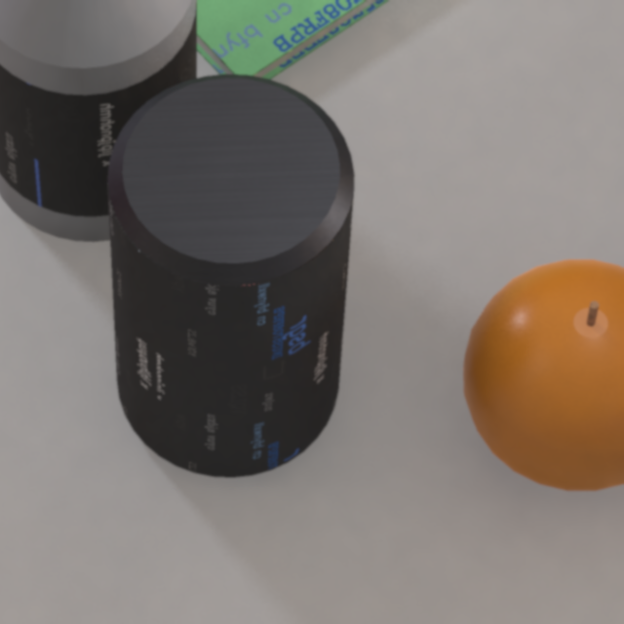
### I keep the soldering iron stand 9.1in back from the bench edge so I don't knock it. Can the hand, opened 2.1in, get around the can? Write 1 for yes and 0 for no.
0

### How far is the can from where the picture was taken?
I'd estimate 34.5in.

